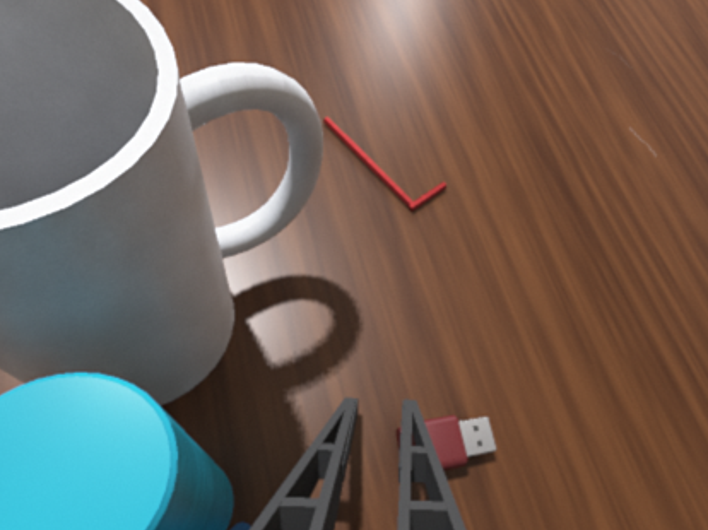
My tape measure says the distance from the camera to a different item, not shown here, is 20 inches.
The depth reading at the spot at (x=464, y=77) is 10.4 inches.
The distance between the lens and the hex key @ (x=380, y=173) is 8.7 inches.
